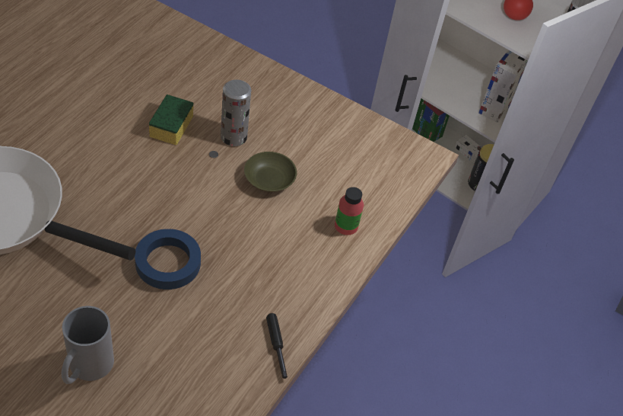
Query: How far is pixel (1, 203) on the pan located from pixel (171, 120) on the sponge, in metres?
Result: Around 0.36 m.
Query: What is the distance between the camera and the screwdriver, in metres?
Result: Around 1.46 m.
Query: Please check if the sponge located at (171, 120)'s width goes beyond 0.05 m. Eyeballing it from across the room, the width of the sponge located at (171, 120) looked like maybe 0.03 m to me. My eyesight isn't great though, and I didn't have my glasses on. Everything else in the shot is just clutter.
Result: Yes.
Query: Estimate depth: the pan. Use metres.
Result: Its depth is about 1.6 m.
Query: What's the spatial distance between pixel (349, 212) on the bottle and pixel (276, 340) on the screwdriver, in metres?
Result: They're about 0.28 m apart.
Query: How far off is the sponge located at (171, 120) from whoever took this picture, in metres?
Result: The sponge located at (171, 120) sits about 1.72 m away.
